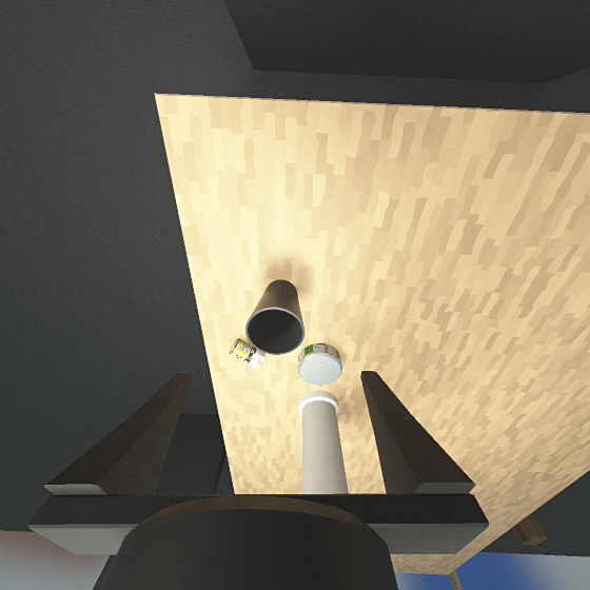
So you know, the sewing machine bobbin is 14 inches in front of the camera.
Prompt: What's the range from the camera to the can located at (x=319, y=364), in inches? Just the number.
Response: 16

